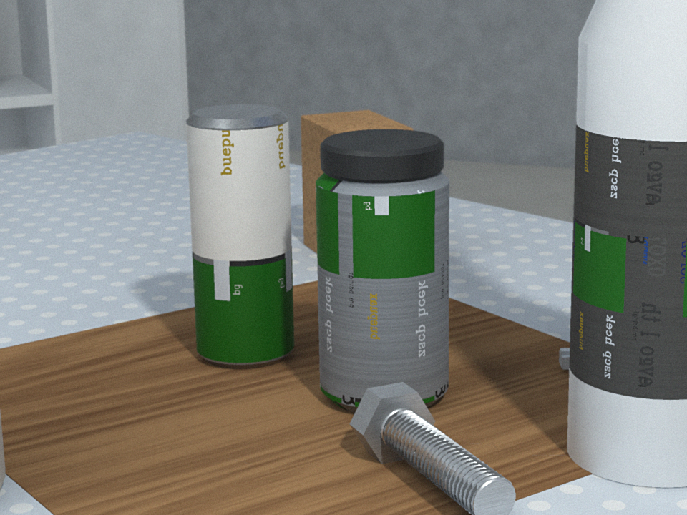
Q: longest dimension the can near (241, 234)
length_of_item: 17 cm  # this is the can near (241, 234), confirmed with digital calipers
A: 17 cm.
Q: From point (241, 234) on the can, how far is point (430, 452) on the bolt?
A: 23 cm.
